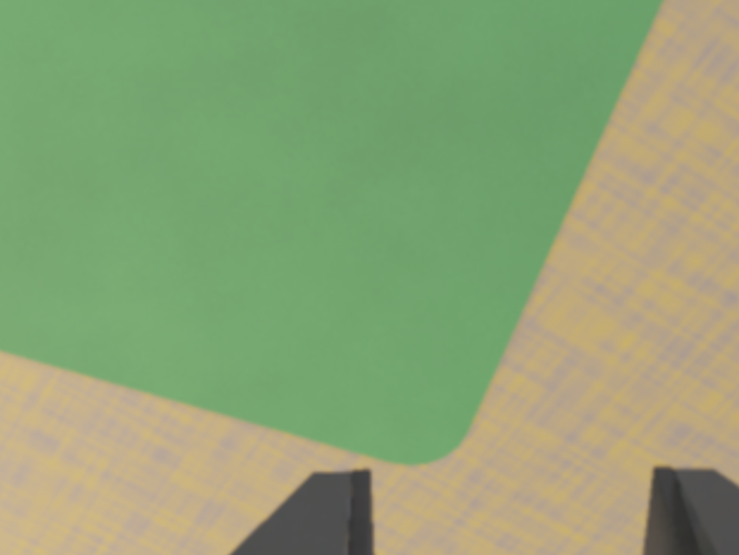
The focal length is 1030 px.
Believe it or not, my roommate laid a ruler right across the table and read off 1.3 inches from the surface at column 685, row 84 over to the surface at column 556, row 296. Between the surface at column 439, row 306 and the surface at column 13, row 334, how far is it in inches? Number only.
2.3
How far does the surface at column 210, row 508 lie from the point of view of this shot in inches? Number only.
6.3
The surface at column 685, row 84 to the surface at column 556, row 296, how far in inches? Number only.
1.3
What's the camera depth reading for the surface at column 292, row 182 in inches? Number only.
5.2
